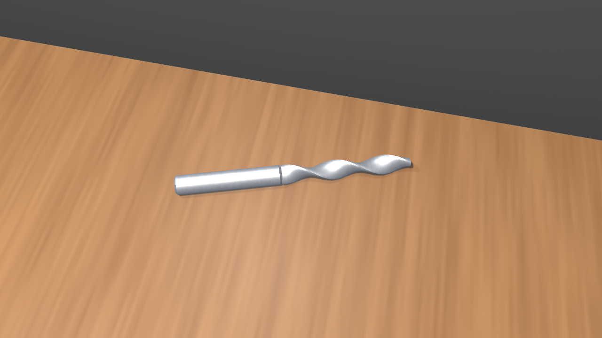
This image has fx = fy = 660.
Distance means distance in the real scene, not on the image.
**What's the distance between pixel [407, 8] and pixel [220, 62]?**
Approximately 7.7 cm.

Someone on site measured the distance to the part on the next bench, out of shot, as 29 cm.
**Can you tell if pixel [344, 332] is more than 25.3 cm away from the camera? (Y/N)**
N

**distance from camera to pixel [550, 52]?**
It's roughly 20.8 cm from the lens.

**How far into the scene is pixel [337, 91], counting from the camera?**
Maybe 24.6 cm.

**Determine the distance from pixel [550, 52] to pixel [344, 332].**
I'd say 10.8 cm.

